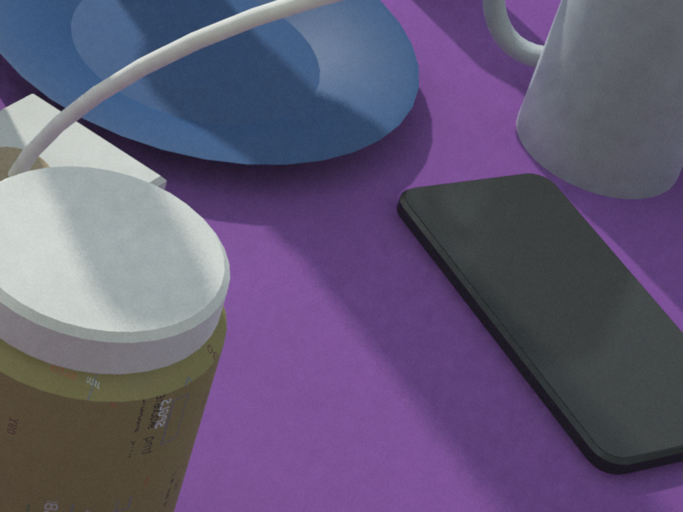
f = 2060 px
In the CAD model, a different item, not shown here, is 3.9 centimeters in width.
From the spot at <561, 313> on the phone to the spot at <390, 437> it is 10.3 centimeters.
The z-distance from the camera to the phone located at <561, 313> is 78.5 centimeters.
